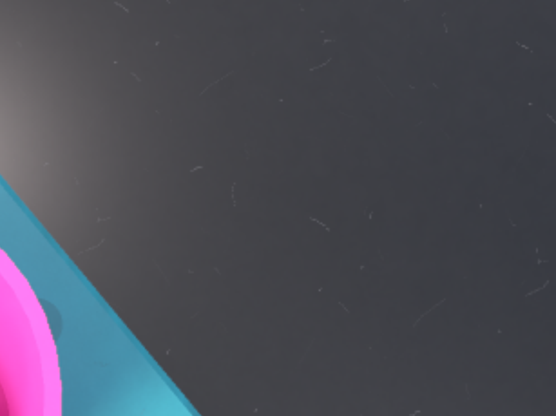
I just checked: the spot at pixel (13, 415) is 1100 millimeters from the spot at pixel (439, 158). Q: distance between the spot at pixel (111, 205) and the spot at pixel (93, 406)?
about 933 millimeters
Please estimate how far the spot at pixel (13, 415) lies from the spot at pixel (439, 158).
1100 millimeters
